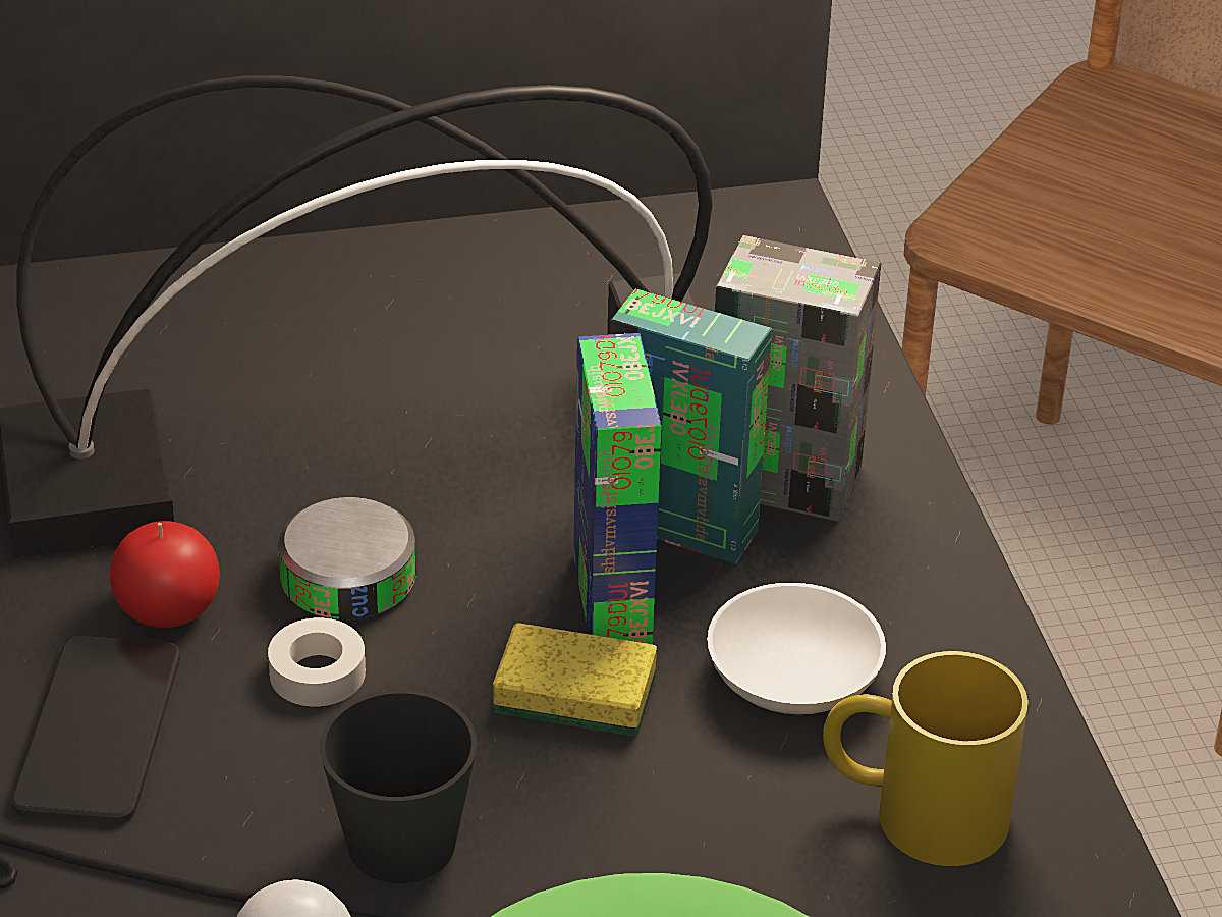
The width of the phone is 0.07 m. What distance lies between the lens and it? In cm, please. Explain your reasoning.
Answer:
Physical span ~ 7.0 cm (given)
Edge pixels: (41, 713), (154, 746)
Span in the image = sqrt((154 - 41)**2 + (746 - 713)**2) = 118 px
Focal length ~ 2910 px
Depth = focal length * physical span / span in the image = 2910 * 7.0 / 118 = 172.6 cm
